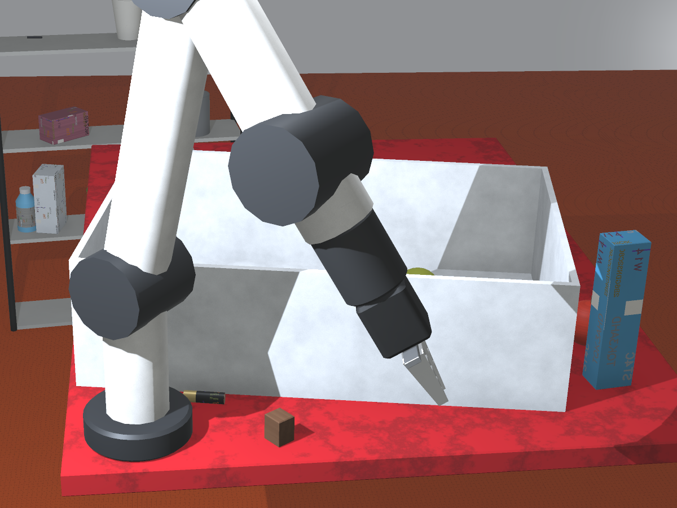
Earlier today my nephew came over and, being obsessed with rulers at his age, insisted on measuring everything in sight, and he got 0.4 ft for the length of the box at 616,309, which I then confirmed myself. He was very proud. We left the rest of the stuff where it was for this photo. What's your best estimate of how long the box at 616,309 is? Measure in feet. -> 0.4 ft
